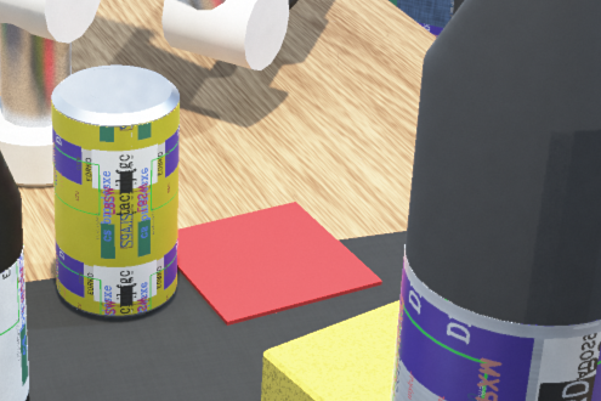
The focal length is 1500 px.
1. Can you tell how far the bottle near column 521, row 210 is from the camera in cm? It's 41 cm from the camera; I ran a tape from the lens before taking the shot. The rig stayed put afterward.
41 cm
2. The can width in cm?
5.2 cm
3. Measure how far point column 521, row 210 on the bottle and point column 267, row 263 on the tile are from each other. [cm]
27.9 cm
